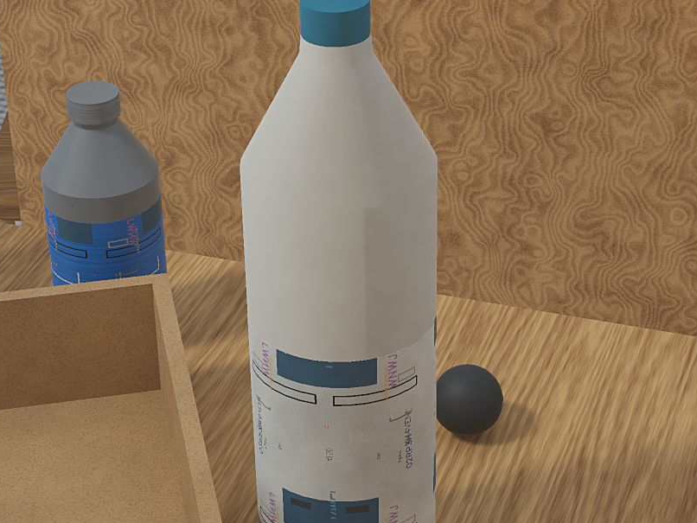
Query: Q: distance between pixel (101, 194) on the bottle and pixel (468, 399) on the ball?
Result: 23.5 cm.
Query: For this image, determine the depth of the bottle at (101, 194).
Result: 106.4 cm.
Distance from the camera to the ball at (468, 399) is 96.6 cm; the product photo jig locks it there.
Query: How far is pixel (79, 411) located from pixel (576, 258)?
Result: 46.3 cm.
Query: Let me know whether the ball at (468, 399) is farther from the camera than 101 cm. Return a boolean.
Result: False
